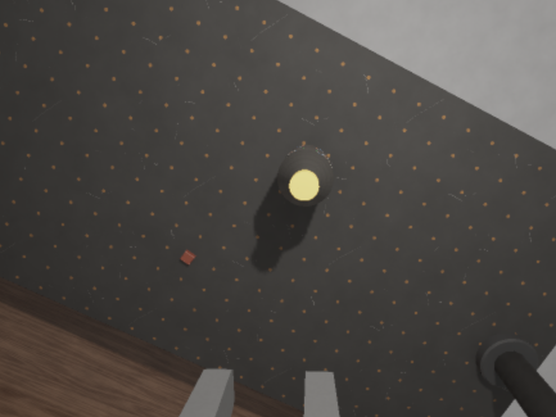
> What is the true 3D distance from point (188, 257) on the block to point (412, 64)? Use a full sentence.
The direct distance between point (188, 257) on the block and point (412, 64) works out to 964 mm.
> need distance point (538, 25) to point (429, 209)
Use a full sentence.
Going straight from point (538, 25) to point (429, 209) covers 982 mm.
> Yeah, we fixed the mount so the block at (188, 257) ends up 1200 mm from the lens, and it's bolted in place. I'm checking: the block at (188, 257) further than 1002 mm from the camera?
yes
